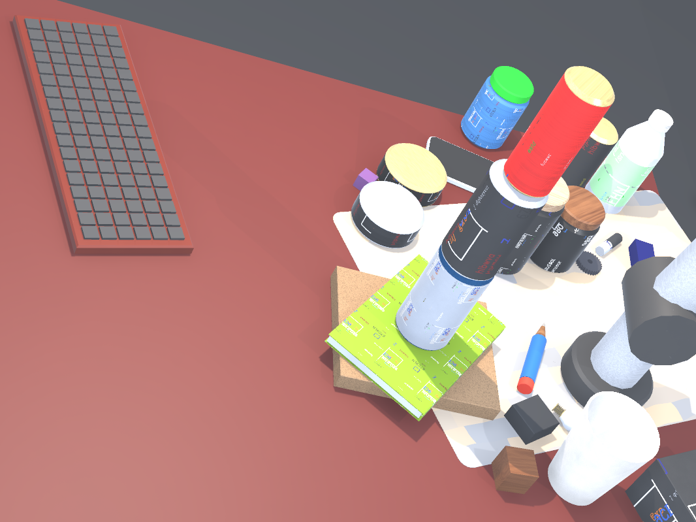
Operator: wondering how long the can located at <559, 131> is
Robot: 0.14 metres
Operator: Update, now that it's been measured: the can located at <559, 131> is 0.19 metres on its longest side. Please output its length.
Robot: 0.19 metres
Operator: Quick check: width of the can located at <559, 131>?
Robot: 0.07 metres
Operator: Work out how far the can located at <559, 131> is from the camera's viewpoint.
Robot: 1.71 metres
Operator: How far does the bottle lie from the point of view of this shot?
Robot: 2.42 metres
